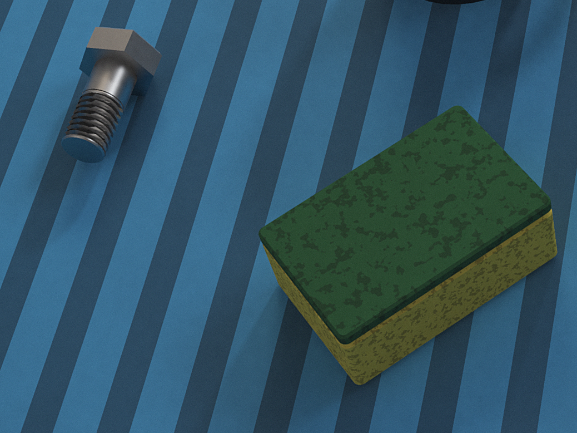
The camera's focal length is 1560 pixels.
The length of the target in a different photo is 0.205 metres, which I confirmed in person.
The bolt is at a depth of 0.666 metres.
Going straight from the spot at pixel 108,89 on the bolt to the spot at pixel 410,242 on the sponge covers 0.167 metres.
